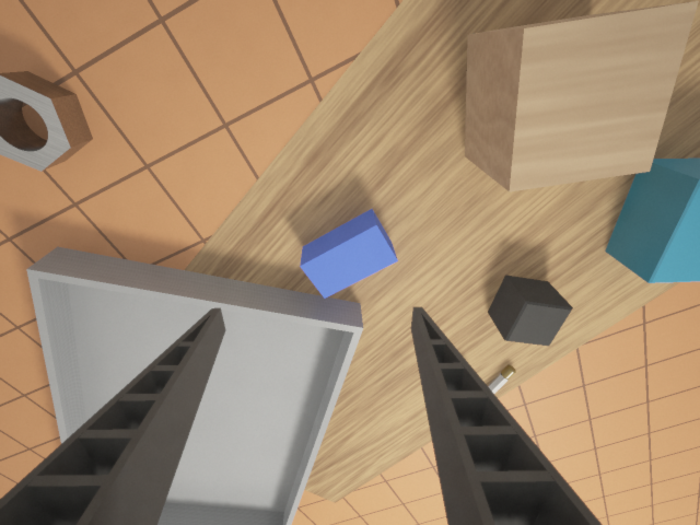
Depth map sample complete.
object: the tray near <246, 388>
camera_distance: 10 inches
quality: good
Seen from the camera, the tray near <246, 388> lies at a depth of 10 inches.
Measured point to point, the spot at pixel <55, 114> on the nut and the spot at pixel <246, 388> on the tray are 7.4 inches apart.
